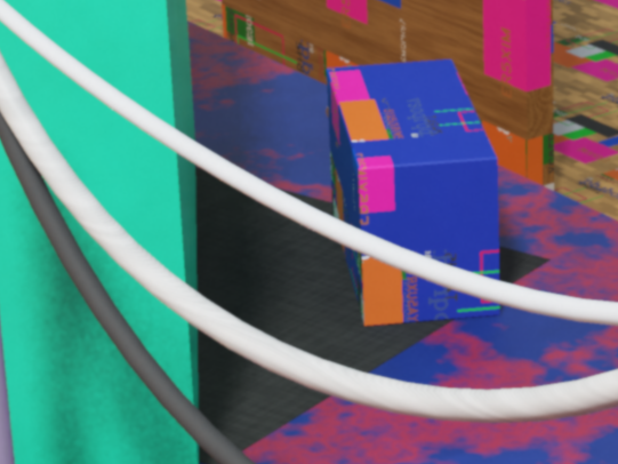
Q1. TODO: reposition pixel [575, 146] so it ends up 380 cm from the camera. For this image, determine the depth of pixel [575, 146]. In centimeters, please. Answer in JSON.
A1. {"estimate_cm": 344.6}

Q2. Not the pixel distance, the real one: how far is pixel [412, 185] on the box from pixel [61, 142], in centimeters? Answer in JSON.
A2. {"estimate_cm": 22.4}

